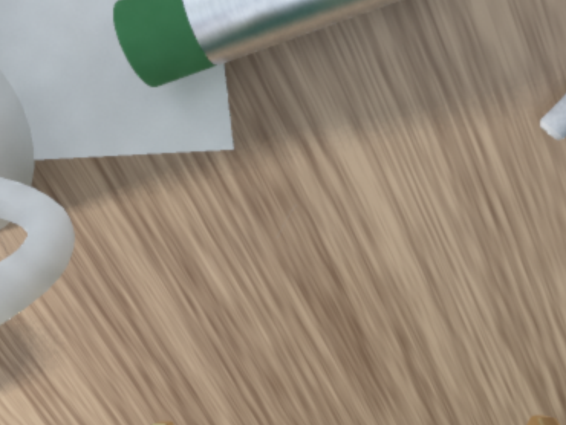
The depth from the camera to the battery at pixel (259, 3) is 4.5 in.
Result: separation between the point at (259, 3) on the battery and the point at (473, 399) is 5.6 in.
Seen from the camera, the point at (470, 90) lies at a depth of 5.7 in.
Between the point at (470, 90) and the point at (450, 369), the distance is 3.6 in.
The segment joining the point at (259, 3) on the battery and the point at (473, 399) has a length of 5.6 in.
